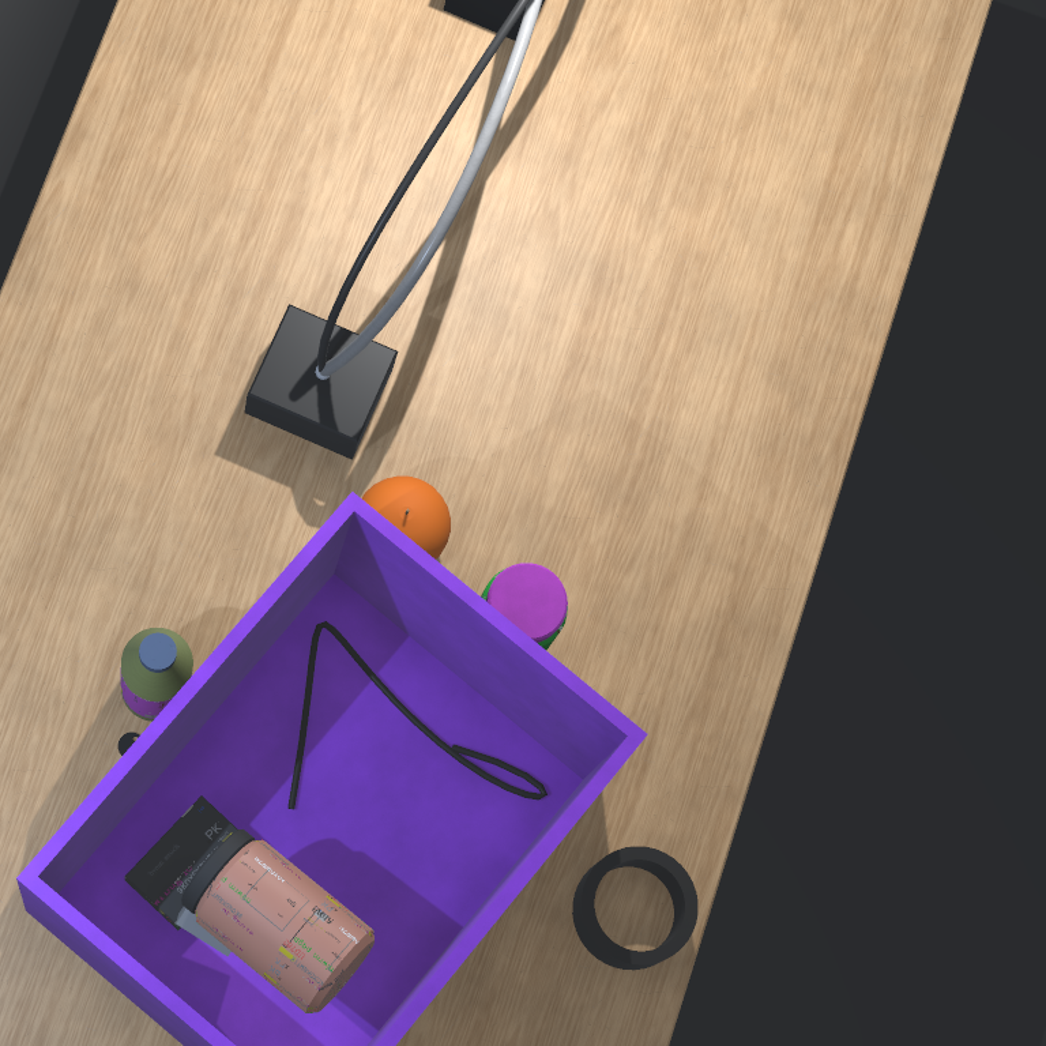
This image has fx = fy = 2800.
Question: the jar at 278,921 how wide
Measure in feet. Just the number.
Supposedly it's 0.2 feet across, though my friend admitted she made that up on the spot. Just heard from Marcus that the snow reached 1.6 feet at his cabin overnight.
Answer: 0.3

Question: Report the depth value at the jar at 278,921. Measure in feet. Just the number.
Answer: 7.2

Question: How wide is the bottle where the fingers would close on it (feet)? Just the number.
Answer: 0.2

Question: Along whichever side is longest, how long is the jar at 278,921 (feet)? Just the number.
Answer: 0.5

